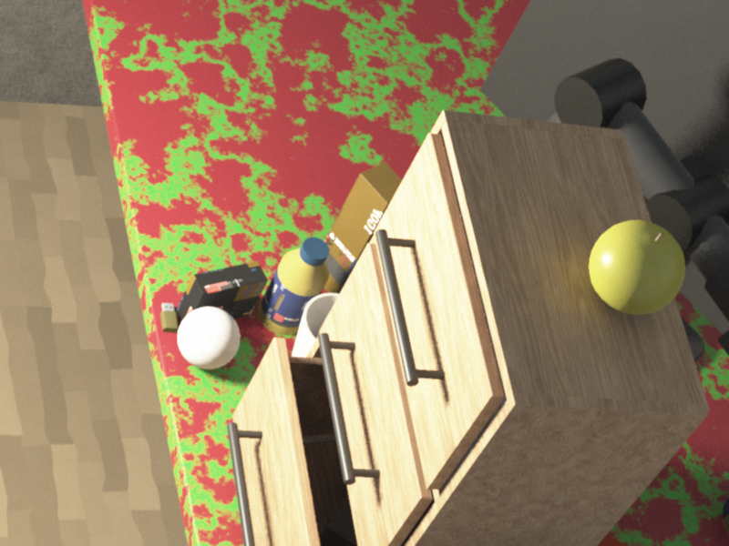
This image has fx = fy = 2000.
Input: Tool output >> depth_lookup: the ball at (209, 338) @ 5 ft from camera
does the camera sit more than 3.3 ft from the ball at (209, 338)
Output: yes
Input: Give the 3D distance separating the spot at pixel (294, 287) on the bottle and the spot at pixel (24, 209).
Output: 3.3 ft
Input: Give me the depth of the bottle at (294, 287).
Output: 5.1 ft
